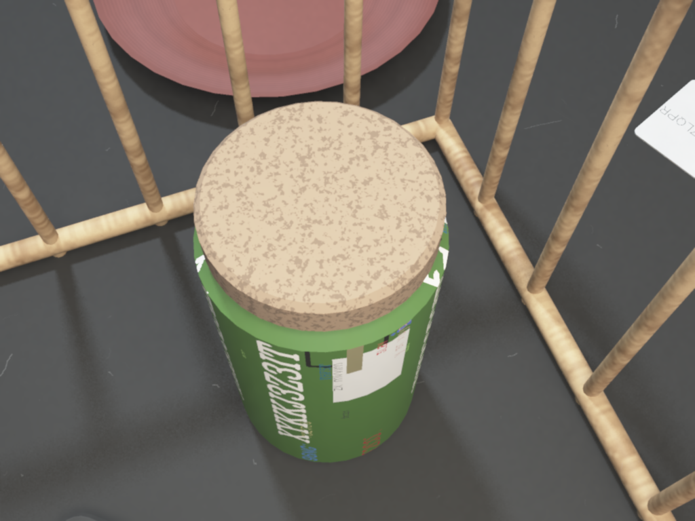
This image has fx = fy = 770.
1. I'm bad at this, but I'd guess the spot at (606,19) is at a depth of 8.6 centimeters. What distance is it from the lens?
About 43.8 centimeters
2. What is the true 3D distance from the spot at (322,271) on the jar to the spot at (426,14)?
About 25.9 centimeters
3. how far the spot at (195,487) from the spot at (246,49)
About 23.2 centimeters
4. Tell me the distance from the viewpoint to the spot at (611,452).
About 30.9 centimeters
